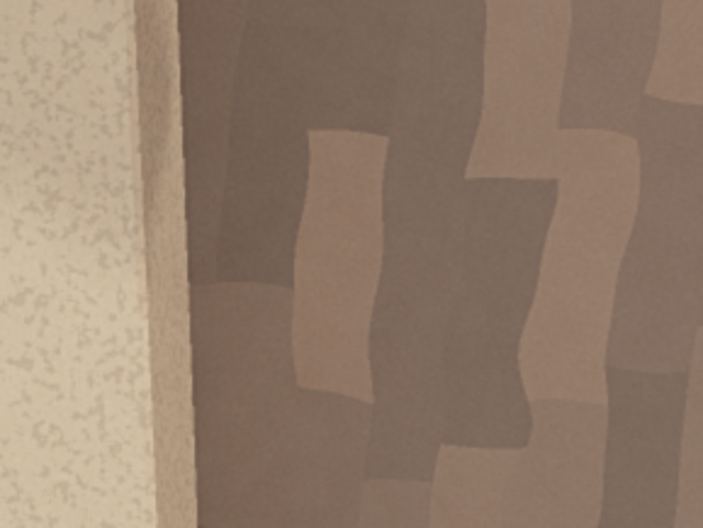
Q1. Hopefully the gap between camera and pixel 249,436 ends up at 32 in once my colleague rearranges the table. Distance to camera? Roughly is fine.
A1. 7 in

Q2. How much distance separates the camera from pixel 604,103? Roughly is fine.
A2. 7 in

